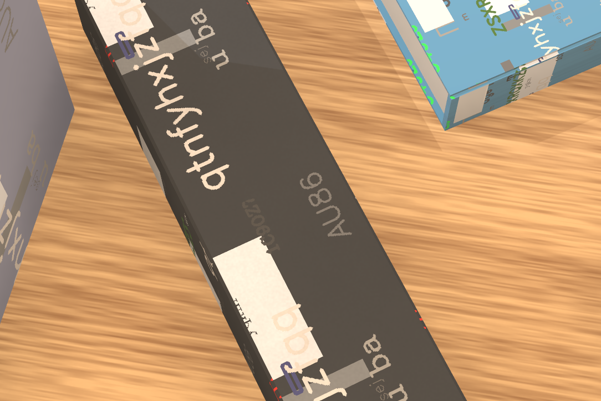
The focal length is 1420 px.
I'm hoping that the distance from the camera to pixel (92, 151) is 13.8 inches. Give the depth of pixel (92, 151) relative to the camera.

16.1 inches

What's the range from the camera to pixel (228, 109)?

14.7 inches

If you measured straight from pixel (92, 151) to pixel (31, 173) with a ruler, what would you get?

1.1 inches

